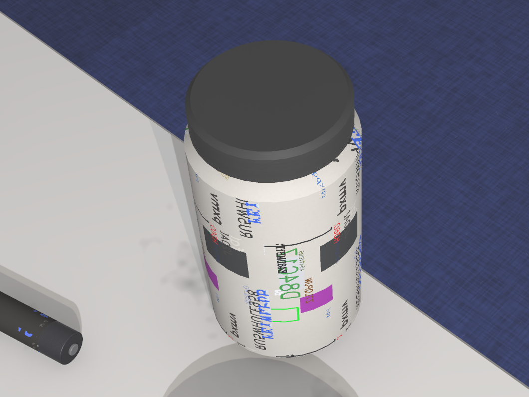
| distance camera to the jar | 36 centimetres. |
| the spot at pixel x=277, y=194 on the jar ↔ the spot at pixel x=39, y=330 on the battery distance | 14 centimetres. |
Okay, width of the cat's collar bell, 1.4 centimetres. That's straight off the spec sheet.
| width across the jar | 6 centimetres. |
